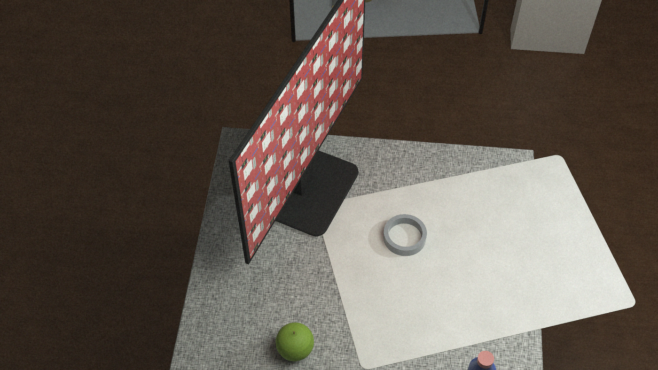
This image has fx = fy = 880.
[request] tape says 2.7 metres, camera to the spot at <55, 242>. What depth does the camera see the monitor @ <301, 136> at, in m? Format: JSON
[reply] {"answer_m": 1.69}
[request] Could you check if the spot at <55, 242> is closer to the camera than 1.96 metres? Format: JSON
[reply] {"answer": false}
